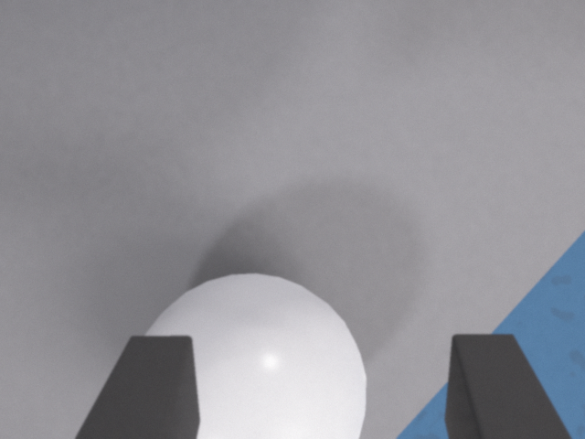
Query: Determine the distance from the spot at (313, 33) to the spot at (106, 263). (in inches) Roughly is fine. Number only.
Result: 3
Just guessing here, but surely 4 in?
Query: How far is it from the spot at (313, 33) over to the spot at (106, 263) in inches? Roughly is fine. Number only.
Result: 3
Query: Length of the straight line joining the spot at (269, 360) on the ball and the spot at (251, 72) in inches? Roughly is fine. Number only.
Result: 3
